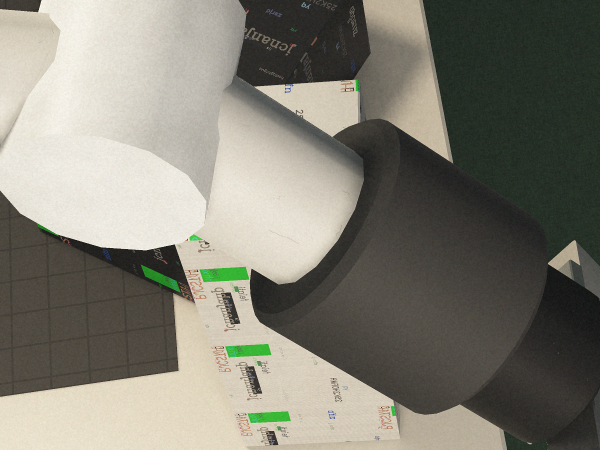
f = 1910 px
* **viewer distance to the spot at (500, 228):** 57 centimeters
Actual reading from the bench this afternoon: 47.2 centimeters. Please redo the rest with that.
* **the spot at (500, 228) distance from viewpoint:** 47.2 centimeters
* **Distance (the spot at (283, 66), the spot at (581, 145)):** 96.4 centimeters
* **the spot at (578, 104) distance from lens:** 173.2 centimeters
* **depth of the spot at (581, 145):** 170.8 centimeters
